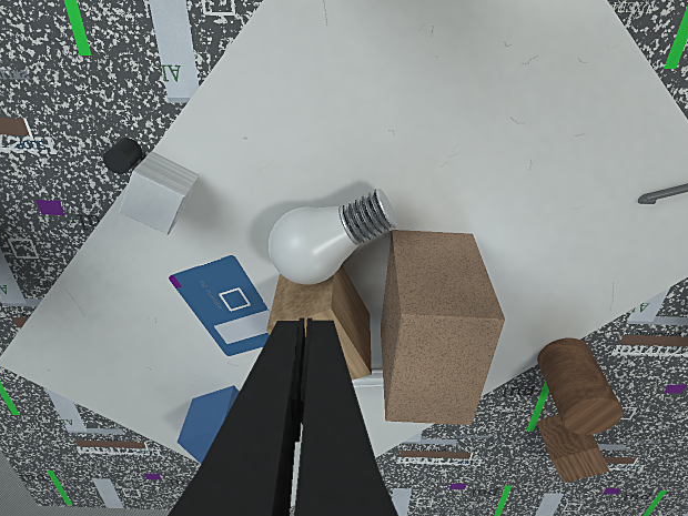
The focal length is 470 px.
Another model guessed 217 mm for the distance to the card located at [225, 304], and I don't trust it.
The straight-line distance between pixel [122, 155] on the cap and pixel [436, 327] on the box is 198 mm.
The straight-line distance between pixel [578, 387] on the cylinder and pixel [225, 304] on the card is 255 mm.
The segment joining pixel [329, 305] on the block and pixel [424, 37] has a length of 154 mm.
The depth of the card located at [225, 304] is 349 mm.
